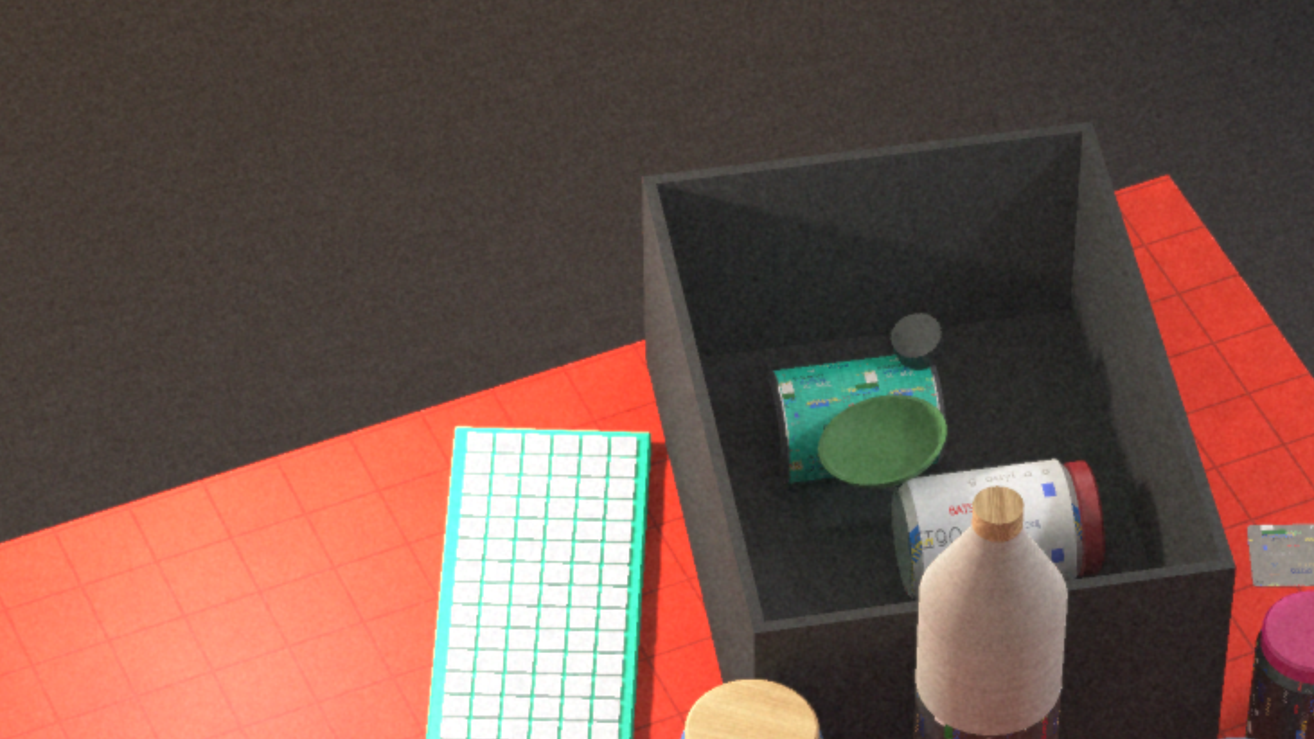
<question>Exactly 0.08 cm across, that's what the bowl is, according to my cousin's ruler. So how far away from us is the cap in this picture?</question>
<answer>3.48 m</answer>
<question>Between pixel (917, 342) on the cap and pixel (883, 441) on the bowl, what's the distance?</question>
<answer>0.07 m</answer>
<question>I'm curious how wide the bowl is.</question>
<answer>It looks closer to 0.08 m, so I'd double-check that 0.08 cm.</answer>
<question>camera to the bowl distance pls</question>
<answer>3.46 m</answer>
